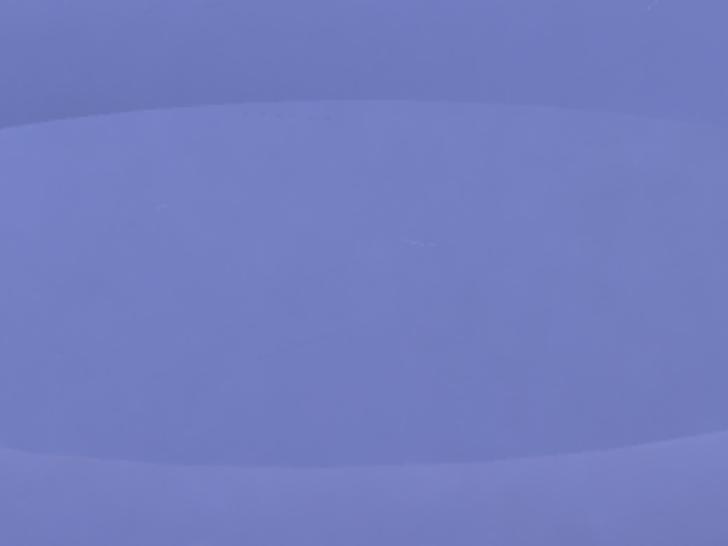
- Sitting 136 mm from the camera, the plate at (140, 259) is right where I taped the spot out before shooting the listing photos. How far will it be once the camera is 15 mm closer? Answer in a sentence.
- Going by the figure you gave, it's 121 mm.
